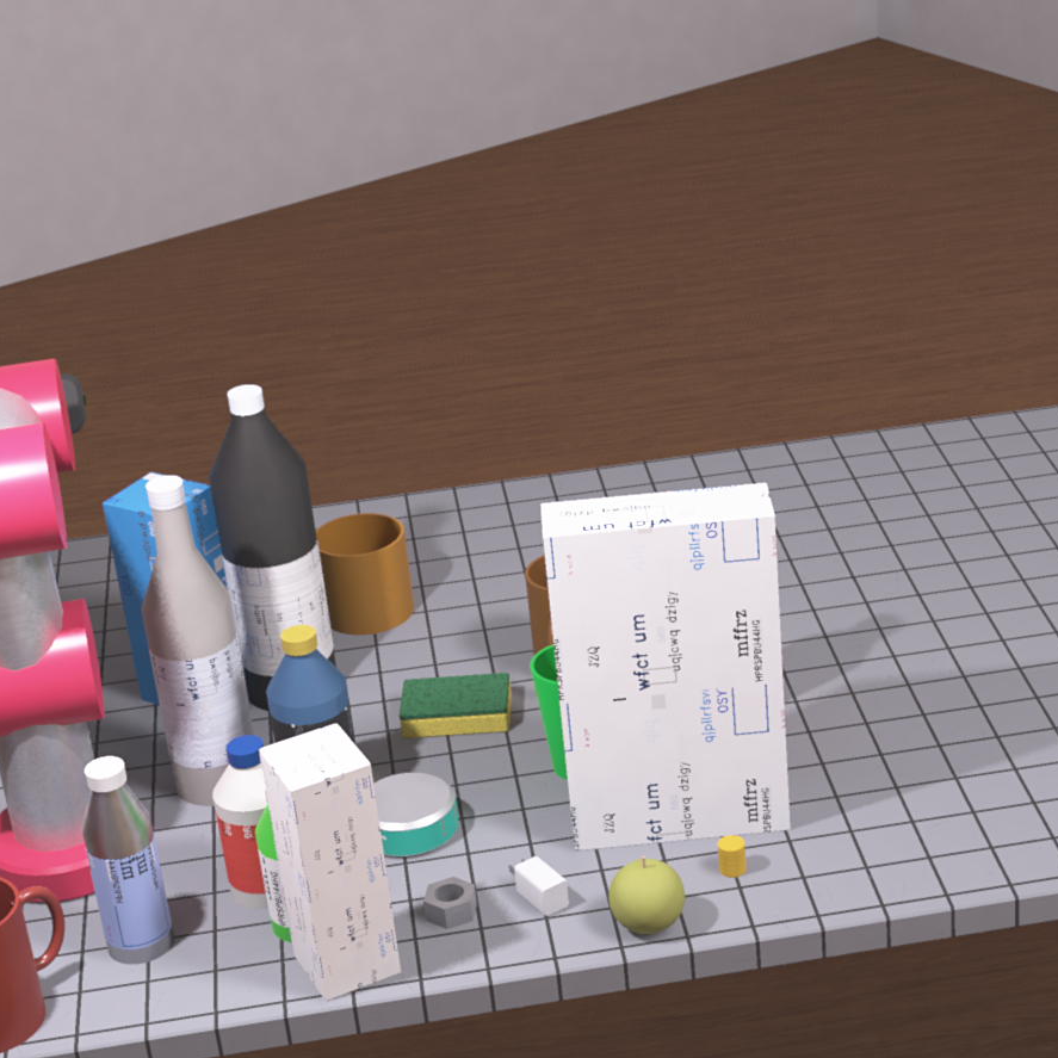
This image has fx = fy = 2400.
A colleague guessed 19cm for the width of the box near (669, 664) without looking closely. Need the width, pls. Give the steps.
Distance from the camera ≈ 195.6 cm
Edges: (558, 677), (780, 655)
Span in the image = √((780 − 558)² + (677 − 655)²) = 223 px
Physical span = distance from the camera × span in the image ÷ focal length = 195.6 × 223 ÷ 2400 = 18.2 cm
